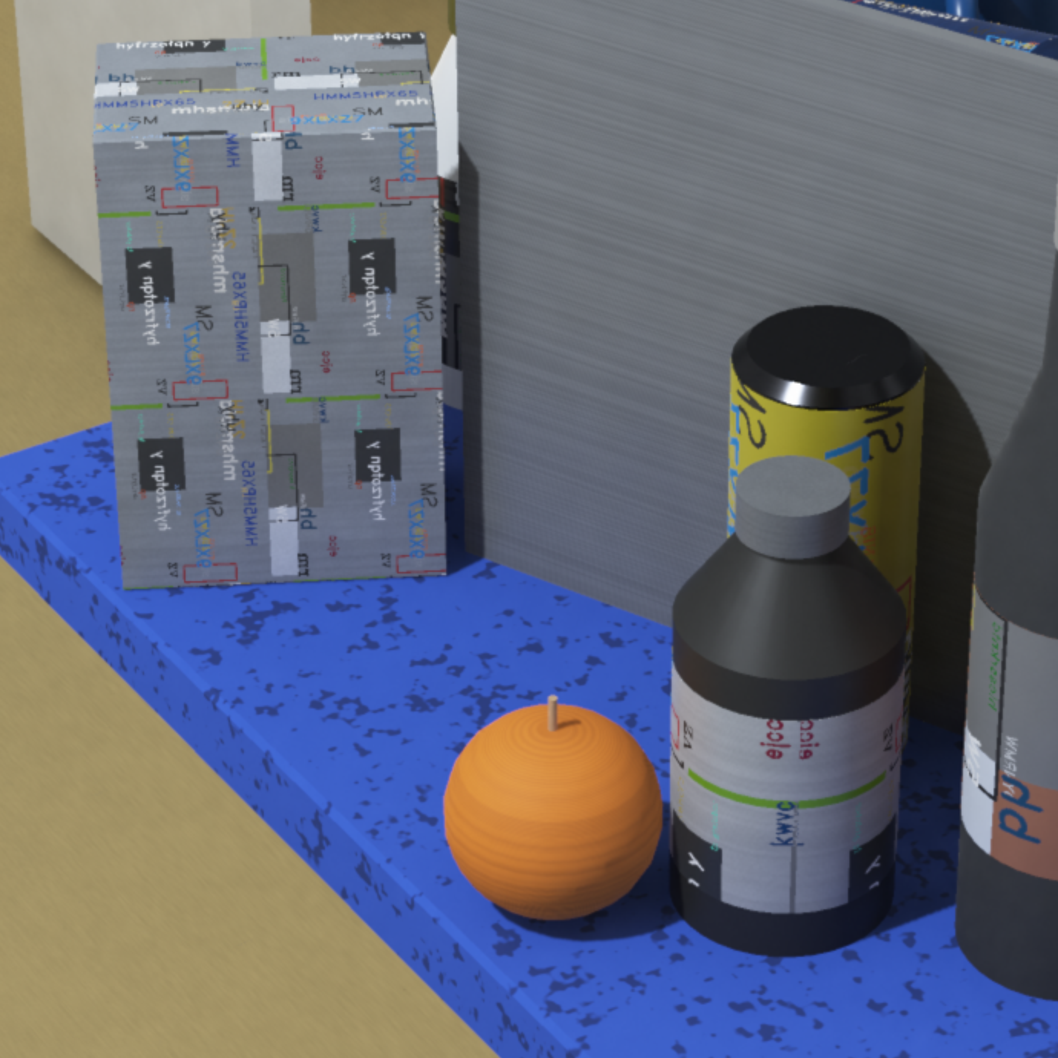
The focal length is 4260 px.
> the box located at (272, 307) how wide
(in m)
0.1 meters
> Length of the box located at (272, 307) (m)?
0.17 meters
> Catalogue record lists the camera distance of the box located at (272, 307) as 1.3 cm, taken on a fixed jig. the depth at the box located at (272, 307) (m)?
That 1.3 cm doesn't fit this picture. I'd estimate 1.26 meters.
